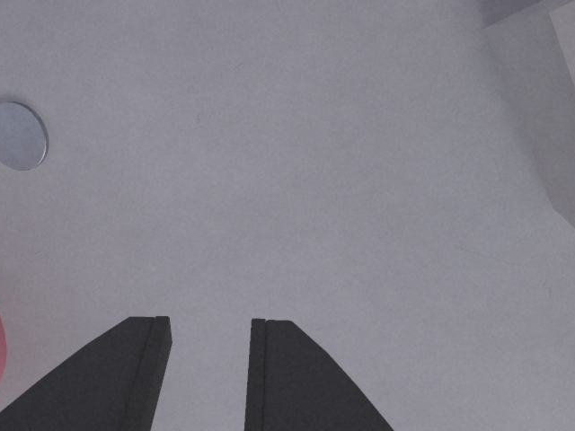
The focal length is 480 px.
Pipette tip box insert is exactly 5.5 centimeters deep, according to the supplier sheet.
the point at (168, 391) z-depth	18.6 centimeters
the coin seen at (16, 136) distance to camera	16 centimeters
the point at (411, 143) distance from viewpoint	14 centimeters
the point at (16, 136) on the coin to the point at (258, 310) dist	10.1 centimeters
